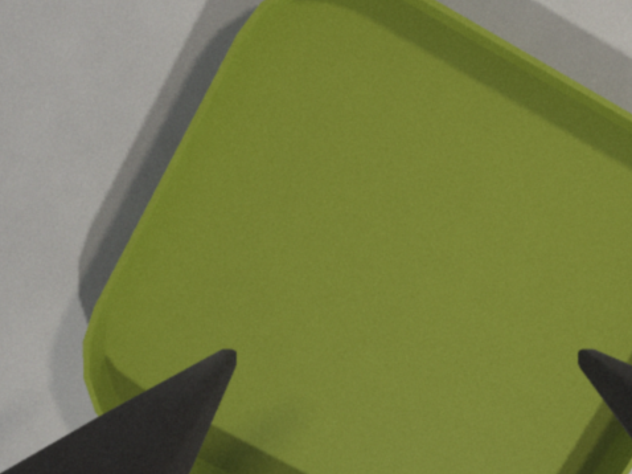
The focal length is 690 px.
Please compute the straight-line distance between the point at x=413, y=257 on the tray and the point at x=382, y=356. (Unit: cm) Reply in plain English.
The direct distance between the point at x=413, y=257 on the tray and the point at x=382, y=356 works out to 3.6 centimetres.
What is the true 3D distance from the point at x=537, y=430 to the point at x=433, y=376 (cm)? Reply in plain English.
The vector from the point at x=537, y=430 to the point at x=433, y=376 has a length of 4.2 centimetres.
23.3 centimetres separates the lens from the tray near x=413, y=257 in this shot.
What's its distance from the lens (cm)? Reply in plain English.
The range from the camera to the tray near x=413, y=257 is 23.3 centimetres.
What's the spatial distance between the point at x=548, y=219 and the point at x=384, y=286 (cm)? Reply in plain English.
The distance from the point at x=548, y=219 to the point at x=384, y=286 is 6 centimetres.
